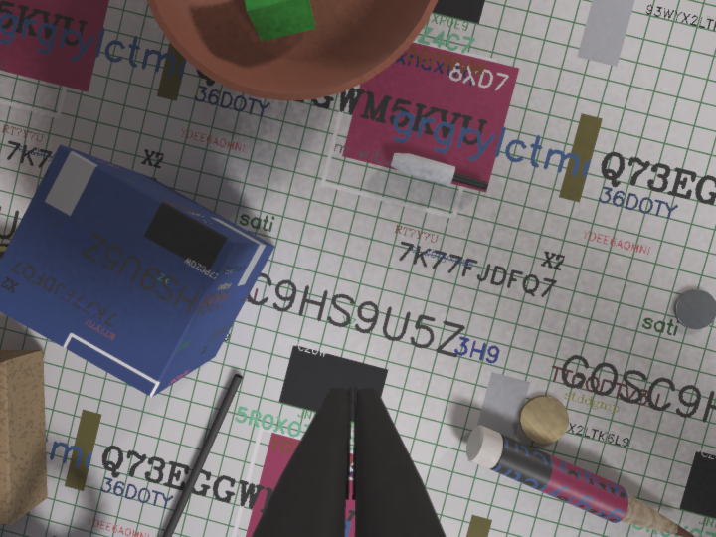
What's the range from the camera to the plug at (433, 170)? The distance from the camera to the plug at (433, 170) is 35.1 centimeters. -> 35.1 centimeters.
